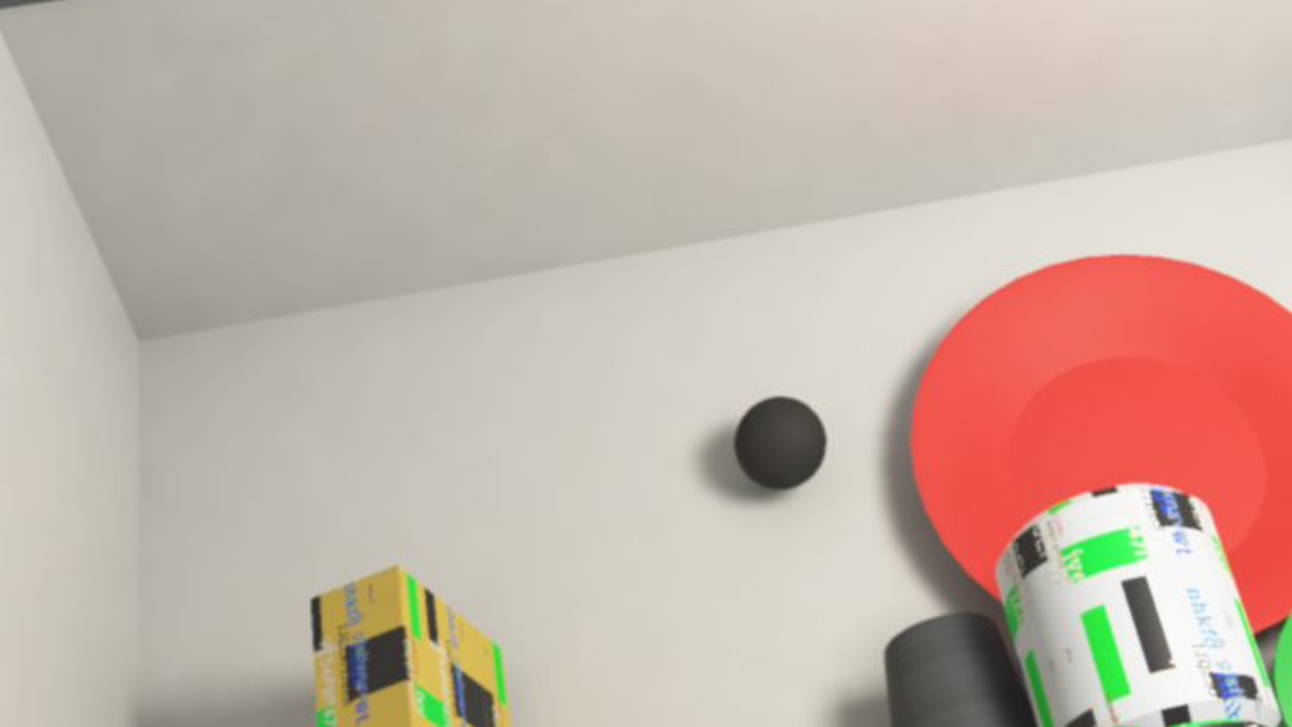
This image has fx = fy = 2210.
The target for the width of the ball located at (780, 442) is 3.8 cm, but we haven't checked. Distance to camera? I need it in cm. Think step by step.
True span ≈ 3.8 cm
Edge pixels: (748, 475), (812, 411)
Span in the image = √((812 − 748)² + (475 − 411)²) = 91 px
Depth = focal length × true span ÷ span in the image = 2210 × 3.8 ÷ 91 = 92.3 cm
